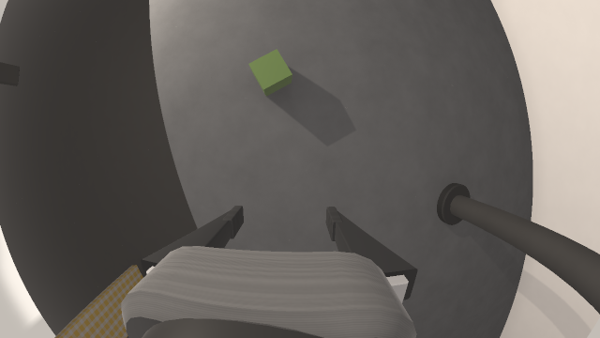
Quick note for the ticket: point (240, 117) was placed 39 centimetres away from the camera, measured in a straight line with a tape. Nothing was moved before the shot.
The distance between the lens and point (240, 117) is 39 centimetres.
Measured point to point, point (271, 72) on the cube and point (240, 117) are 10.4 centimetres apart.
